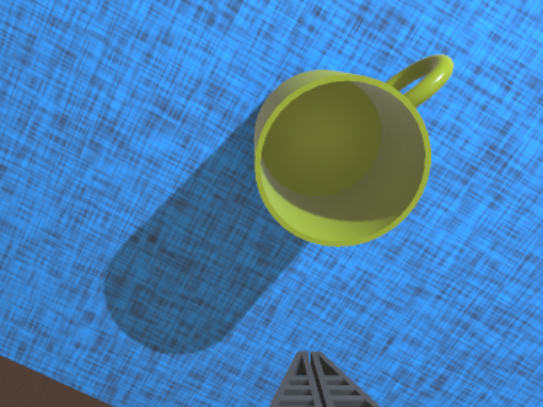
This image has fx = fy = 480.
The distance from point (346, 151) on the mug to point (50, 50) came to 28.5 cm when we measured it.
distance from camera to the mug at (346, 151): 45.3 cm
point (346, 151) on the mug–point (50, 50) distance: 28.5 cm
